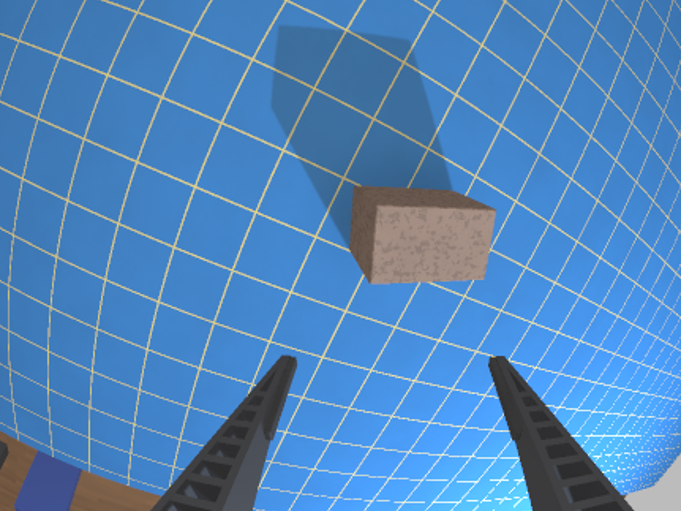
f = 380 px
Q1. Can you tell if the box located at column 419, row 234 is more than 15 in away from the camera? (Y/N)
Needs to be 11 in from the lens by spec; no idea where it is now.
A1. N

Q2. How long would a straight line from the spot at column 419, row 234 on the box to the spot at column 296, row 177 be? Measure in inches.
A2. Measured point to point, the spot at column 419, row 234 on the box and the spot at column 296, row 177 are 4.2 in apart.

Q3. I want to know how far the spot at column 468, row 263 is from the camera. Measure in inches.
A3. The depth at the spot at column 468, row 263 is 10 in.

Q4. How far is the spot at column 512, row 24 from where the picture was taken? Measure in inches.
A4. The camera sees the spot at column 512, row 24 at a depth of 10.4 in.

